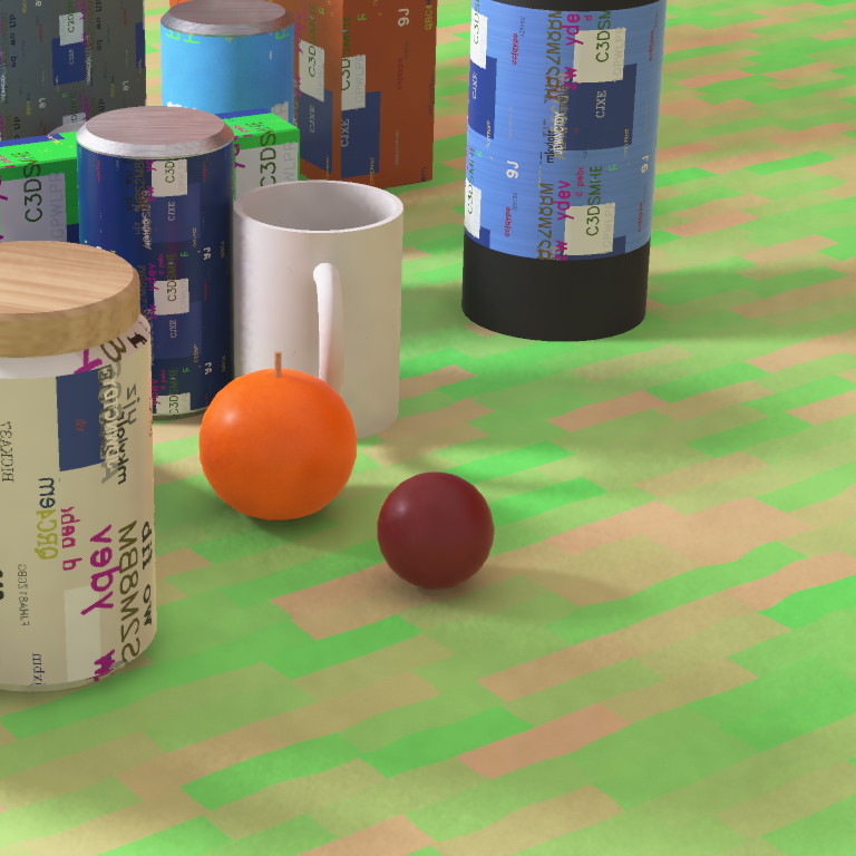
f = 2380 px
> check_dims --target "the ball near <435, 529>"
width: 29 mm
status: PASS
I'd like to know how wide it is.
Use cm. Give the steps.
True size ≈ 2.9 cm, as given
Answer: 2.9 cm
